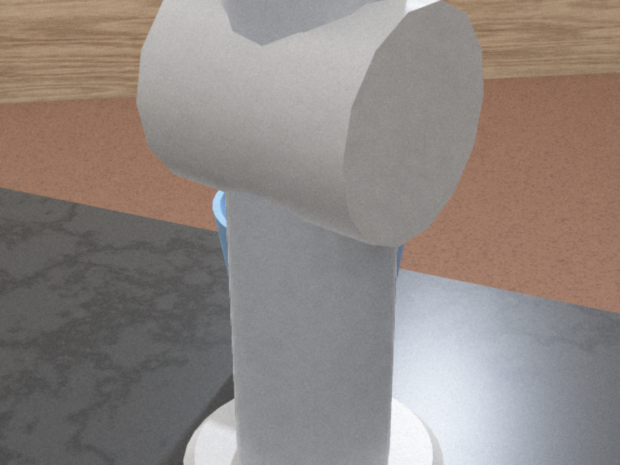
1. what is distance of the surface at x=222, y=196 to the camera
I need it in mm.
450 mm.
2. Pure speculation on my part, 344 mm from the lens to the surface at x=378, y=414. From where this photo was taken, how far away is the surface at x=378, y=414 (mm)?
346 mm.
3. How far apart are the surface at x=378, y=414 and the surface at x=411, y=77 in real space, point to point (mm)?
118 mm.
